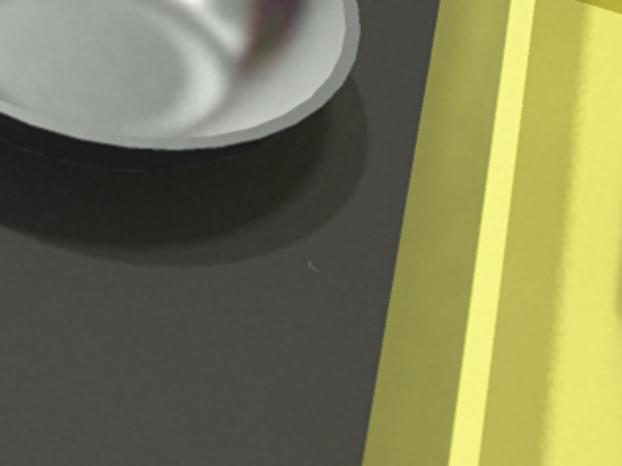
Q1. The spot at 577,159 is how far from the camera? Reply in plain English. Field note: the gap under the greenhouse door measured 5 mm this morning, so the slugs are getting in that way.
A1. 584 mm, roughly.

